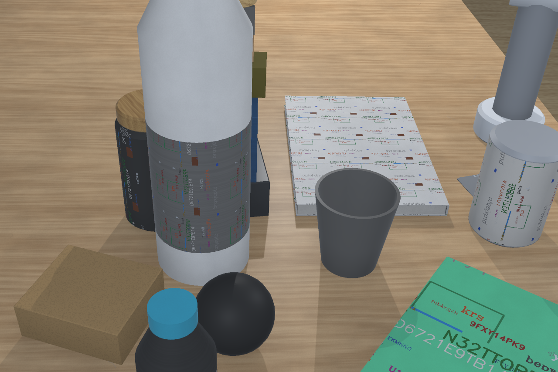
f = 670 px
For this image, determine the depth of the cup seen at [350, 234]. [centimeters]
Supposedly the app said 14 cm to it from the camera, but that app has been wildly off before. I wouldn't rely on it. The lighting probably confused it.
59

